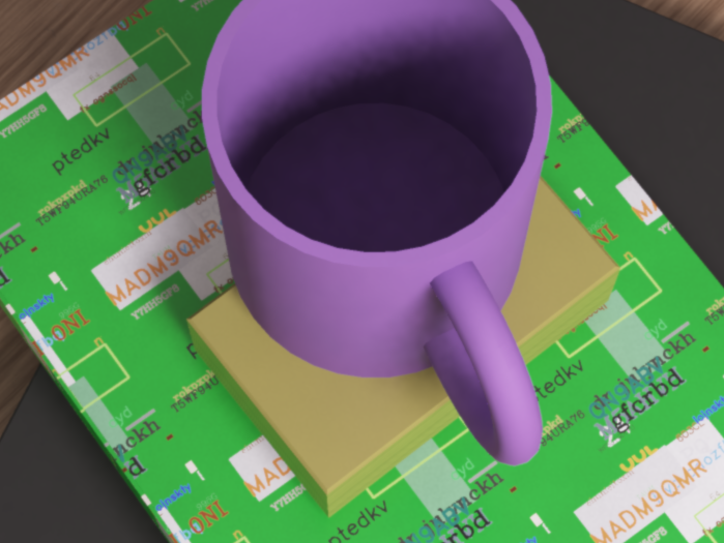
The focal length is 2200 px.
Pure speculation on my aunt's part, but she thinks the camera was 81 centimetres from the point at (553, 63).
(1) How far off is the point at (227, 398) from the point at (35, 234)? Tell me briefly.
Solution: My estimate is 6.4 centimetres.
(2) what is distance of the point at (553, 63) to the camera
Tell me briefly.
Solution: About 59.2 centimetres.
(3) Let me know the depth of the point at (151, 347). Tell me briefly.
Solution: The point at (151, 347) sits about 53.9 centimetres away.
